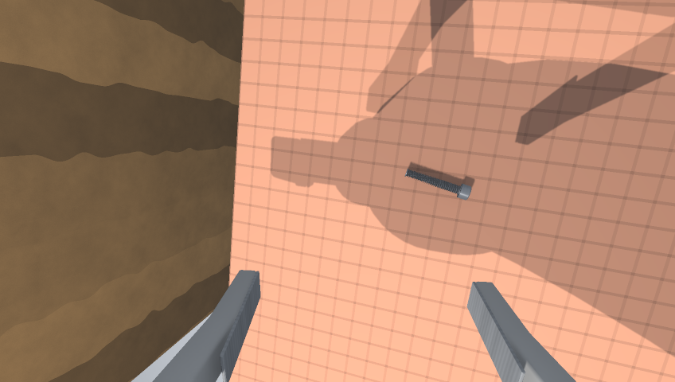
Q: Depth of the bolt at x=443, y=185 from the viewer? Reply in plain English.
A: 21.2 cm or so.
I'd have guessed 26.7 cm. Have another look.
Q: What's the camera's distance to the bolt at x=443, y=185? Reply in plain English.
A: Depth: 21.2 cm.
